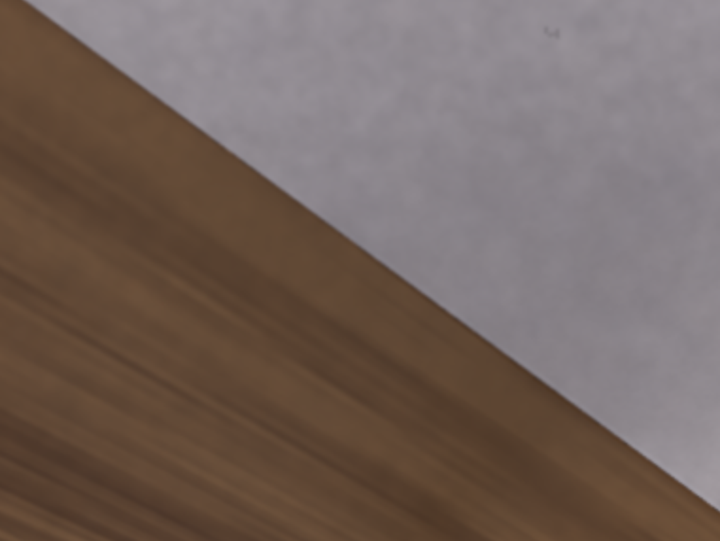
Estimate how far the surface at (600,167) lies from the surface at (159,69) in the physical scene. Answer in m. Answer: 0.038
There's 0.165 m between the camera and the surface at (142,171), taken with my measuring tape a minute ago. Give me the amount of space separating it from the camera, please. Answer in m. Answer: 0.165
